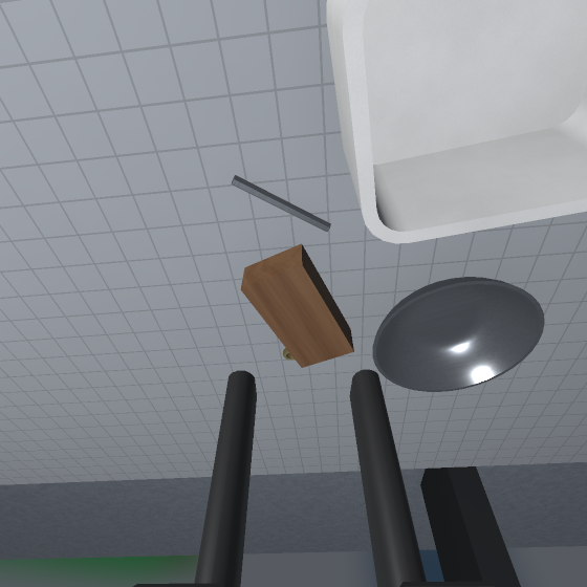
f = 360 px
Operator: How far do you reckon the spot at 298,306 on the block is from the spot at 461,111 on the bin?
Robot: About 16.2 centimeters.
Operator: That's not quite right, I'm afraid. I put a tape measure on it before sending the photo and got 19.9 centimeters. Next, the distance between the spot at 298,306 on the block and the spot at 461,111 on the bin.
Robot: 19.9 centimeters.
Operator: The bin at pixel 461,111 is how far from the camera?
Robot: About 25.3 centimeters.
